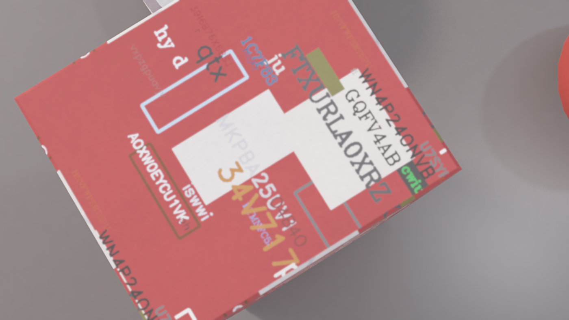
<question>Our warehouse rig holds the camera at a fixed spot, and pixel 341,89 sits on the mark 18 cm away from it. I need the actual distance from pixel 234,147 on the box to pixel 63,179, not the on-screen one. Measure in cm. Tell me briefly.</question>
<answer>3.6 cm</answer>
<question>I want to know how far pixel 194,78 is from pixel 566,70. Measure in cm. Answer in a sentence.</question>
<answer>I get 19.6 cm.</answer>
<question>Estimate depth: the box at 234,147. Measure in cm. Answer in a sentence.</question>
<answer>The depth is 17.9 cm.</answer>
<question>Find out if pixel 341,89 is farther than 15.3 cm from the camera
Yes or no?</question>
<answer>Yes</answer>
